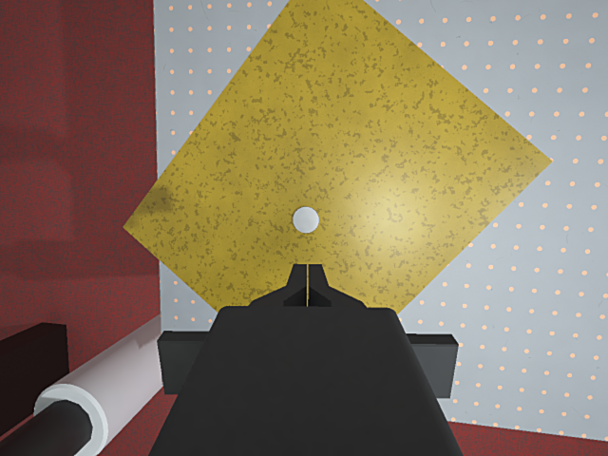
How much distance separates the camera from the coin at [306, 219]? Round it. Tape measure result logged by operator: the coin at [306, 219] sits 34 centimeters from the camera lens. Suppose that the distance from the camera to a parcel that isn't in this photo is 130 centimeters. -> The camera sees the coin at [306, 219] at a depth of 34 centimeters.
